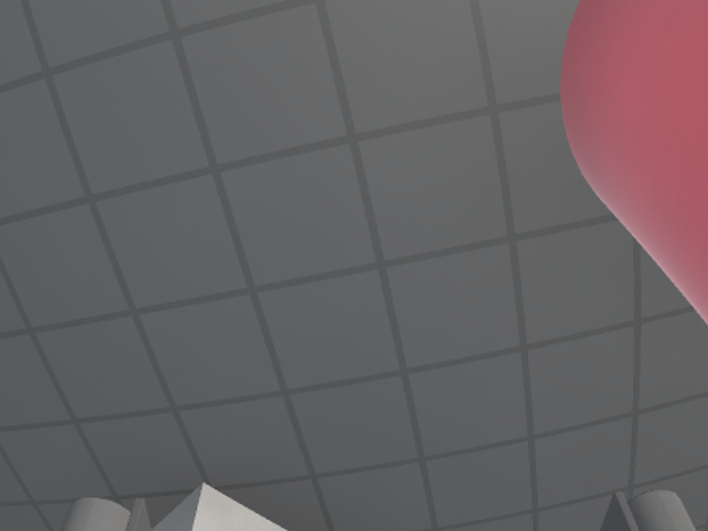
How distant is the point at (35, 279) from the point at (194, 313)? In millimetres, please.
44mm
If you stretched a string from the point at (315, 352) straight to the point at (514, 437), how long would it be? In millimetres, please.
66mm
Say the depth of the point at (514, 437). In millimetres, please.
195mm
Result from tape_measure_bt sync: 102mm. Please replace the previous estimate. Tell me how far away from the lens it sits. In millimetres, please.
102mm
